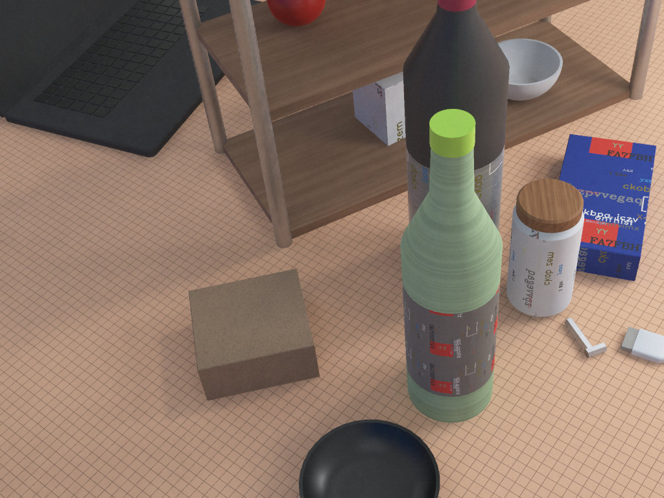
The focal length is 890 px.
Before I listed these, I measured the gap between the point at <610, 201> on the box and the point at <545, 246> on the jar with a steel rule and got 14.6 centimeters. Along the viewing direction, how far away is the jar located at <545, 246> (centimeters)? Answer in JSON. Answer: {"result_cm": 69.5}
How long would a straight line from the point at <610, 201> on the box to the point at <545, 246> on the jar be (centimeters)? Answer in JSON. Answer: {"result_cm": 14.6}
